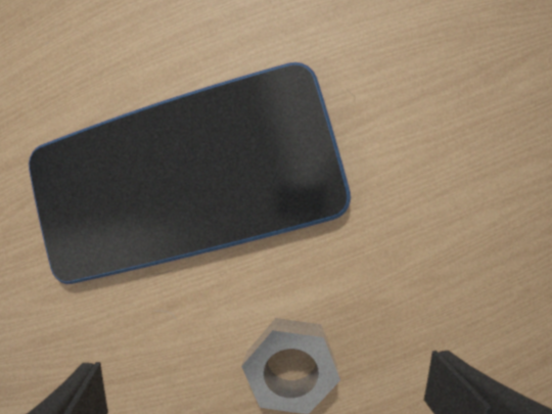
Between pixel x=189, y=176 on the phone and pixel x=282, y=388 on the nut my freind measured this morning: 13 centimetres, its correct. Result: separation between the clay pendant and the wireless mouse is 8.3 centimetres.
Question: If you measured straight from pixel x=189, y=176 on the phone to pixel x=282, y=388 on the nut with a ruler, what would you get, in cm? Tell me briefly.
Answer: It's 13 centimetres.

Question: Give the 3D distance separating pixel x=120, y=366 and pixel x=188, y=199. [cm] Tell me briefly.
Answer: 12 centimetres

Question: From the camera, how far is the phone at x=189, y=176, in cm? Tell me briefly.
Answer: That's 23 centimetres.

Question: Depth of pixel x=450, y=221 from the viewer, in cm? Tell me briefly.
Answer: That's 23 centimetres.

